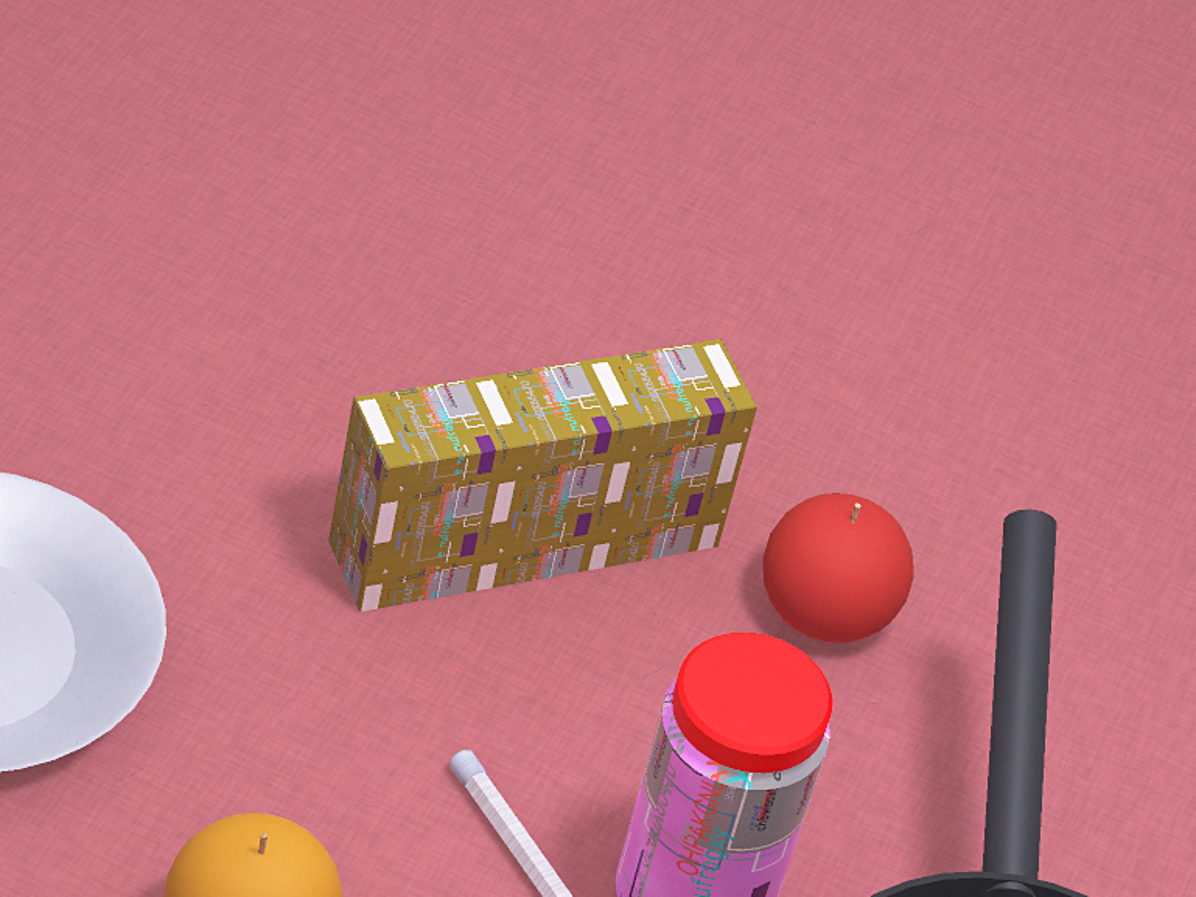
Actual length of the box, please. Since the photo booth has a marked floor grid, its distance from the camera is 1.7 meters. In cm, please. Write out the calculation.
Depth = 170.0 cm (as stated)
Edges: (334, 508), (747, 441)
Size in pixels = √((747 - 334)² + (508 - 441)²) = 418 px
Focal length ≈ 4000 px
Physical size = depth · size in pixels / focal length = 170.0 · 418 / 4000 = 17.8 cm
